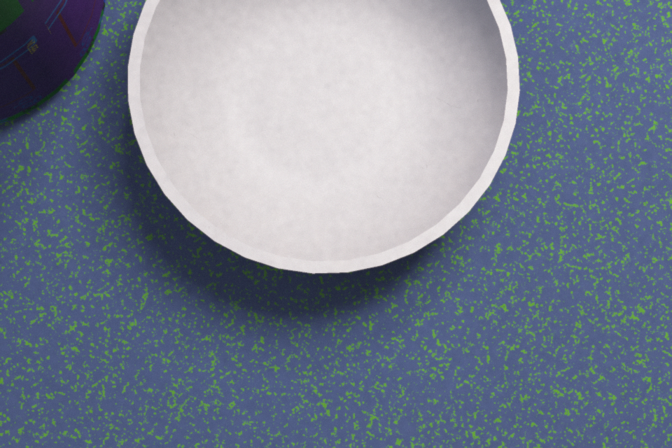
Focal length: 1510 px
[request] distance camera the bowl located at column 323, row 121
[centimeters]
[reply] 40.6cm
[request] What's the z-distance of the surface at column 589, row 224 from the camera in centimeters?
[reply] 40.8cm
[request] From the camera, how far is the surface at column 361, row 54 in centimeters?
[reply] 41cm
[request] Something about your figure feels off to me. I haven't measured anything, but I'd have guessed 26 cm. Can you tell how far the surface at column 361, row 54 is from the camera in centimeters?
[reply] 41cm
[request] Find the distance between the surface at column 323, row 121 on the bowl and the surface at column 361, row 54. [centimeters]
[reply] 2.1cm
